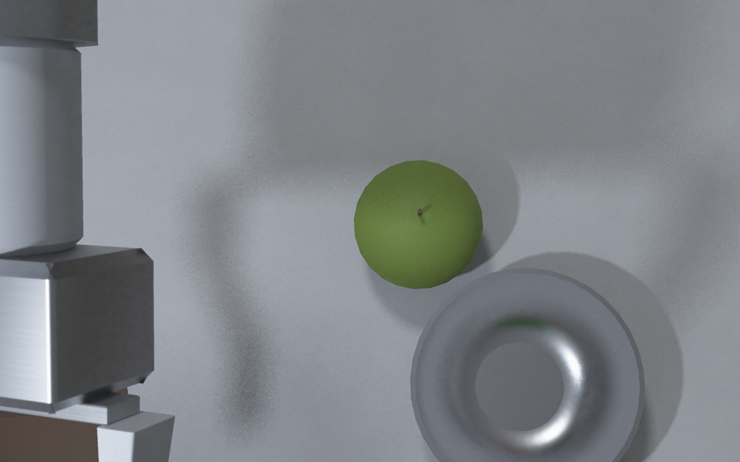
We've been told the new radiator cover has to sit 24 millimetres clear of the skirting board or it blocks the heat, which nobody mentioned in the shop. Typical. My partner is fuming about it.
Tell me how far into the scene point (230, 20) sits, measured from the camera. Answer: ~774 millimetres
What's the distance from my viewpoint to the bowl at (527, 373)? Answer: ~729 millimetres
